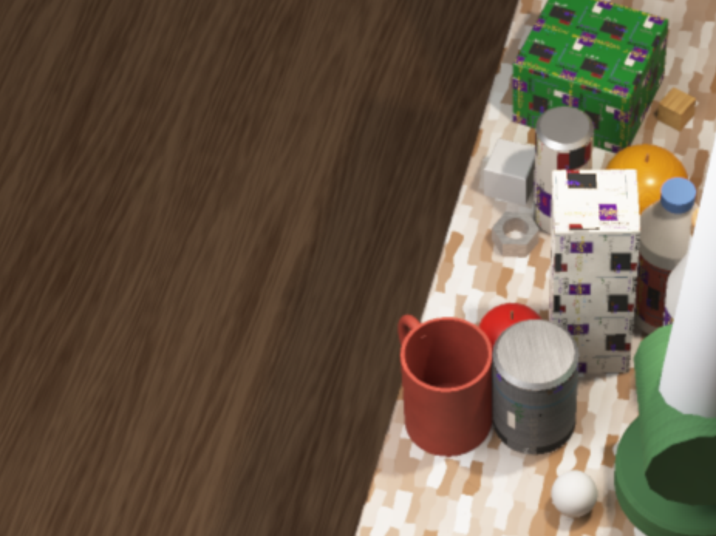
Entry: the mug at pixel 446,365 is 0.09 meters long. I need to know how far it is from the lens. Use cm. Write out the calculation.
True size: about 9.0 cm (given)
Opposite edges: (444, 317), (444, 456)
Size in pixels = 456 - 317 = 139 px
Focal length: about 2400 px
Distance from the camera = focal length * true size / size in pixels = 2400 * 9.0 / 139 = 155.4 cm
